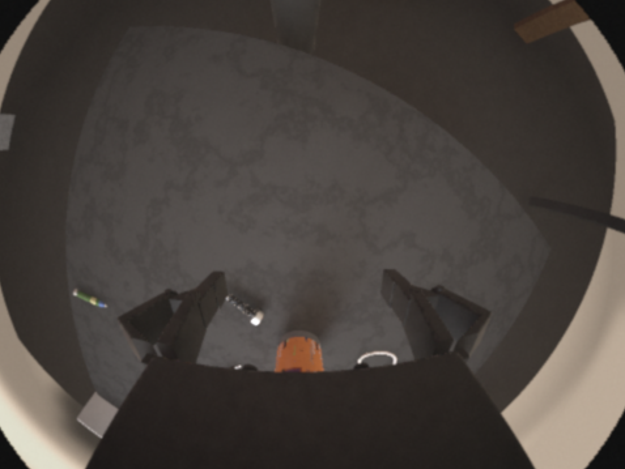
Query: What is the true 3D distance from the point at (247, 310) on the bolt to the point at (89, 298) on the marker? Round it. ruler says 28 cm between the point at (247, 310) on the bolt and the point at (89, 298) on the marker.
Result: 28 cm
